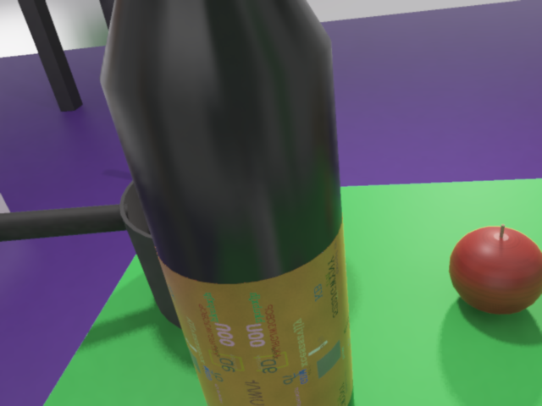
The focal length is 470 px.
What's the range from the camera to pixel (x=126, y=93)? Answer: 150mm.
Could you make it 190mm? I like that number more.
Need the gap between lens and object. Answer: 150mm.
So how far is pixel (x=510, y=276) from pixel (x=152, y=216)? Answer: 250mm.
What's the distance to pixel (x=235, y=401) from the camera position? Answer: 226mm.
